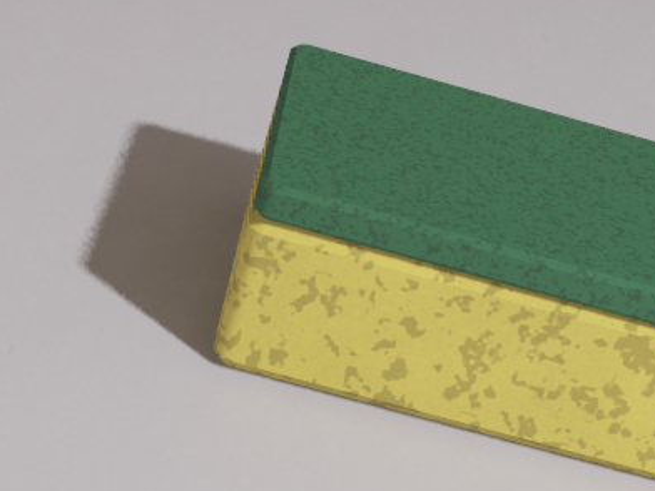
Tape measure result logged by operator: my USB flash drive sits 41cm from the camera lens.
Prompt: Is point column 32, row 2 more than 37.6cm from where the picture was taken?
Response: yes

